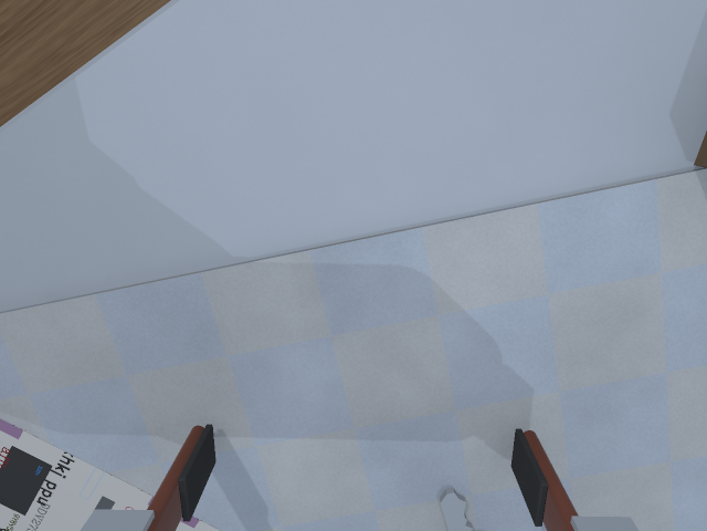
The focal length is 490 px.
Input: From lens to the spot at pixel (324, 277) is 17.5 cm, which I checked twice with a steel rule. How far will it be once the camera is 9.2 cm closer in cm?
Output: That comes to 8.3 cm.
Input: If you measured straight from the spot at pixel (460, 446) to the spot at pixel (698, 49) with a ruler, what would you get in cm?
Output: Going straight from the spot at pixel (460, 446) to the spot at pixel (698, 49) covers 16.1 cm.
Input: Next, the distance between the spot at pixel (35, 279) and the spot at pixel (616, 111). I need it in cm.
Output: Between the spot at pixel (35, 279) and the spot at pixel (616, 111), the distance is 21.2 cm.
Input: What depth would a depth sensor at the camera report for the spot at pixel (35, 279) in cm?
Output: The camera is separated from the spot at pixel (35, 279) by 18.2 cm.
